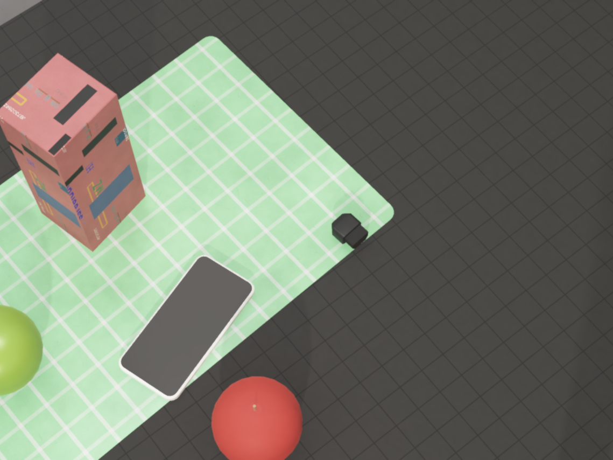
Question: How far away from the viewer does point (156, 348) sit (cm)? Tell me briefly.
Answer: 114.1 centimeters.

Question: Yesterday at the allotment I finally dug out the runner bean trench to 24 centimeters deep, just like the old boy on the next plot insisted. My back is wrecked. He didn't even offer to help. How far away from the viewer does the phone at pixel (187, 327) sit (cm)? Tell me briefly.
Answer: Approximately 115 centimeters.

